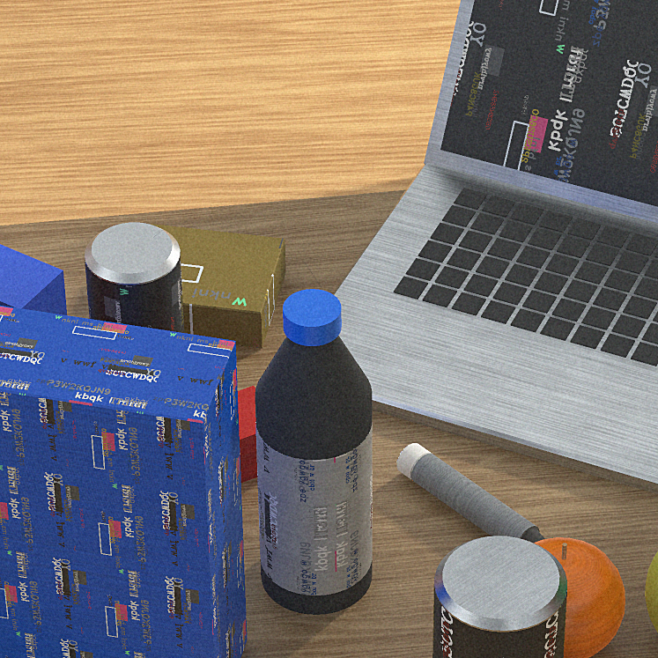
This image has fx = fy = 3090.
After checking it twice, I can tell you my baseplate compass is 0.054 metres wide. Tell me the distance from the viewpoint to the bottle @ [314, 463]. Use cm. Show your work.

True size ≈ 6.1 cm
Endpoints: (256, 453), (371, 450)
Size in pixels = sqrt((371 - 256)^2 + (453 - 450)^2) = 115 px
Distance = focal length * true size / size in pixels = 3090 * 6.1 / 115 = 163.9 cm
